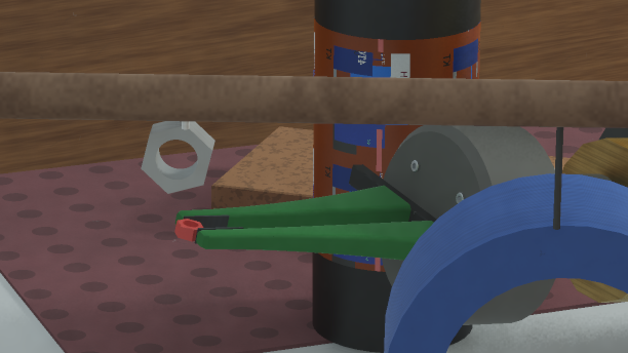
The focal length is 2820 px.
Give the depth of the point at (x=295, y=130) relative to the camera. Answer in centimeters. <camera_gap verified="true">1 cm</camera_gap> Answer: Roughly 153.5 cm. The 1 cm figure must have the wrong number or unit.
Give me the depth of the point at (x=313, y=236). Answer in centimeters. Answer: 110.2 cm
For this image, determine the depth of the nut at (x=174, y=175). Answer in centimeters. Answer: 84 cm
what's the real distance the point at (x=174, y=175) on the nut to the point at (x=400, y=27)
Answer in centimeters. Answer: 42.5 cm
